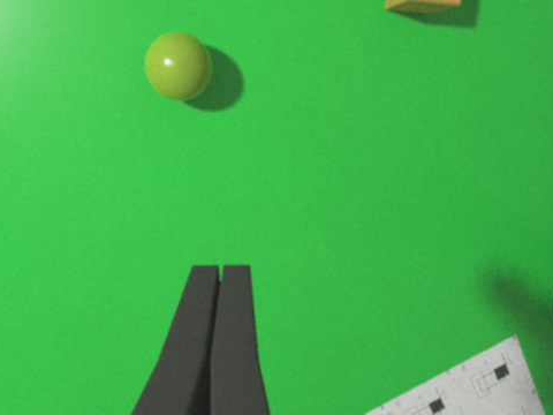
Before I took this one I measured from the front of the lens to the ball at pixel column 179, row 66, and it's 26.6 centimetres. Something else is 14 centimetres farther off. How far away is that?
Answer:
40.6 centimetres.
